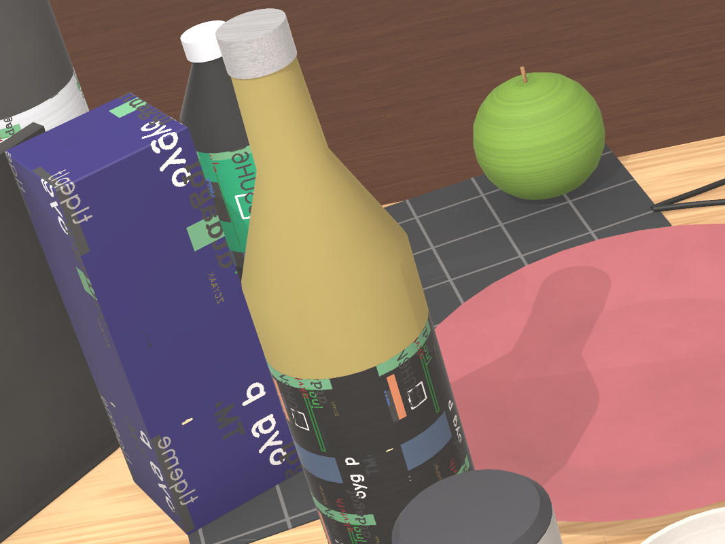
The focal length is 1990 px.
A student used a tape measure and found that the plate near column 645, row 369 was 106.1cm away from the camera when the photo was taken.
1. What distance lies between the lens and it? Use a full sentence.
The scene depth at the plate near column 645, row 369 is 106.1cm.
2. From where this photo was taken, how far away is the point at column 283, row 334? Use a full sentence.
The camera is separated from the point at column 283, row 334 by 85.3cm.
